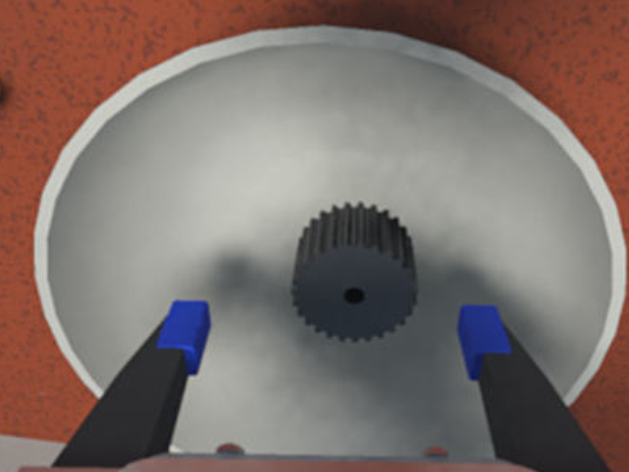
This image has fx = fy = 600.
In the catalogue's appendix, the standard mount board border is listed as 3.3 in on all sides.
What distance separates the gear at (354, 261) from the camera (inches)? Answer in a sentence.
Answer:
The distance from the camera to the gear at (354, 261) is 6.7 in.
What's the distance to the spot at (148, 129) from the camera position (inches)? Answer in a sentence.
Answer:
Along the camera's viewing axis, the spot at (148, 129) is 6 in out.
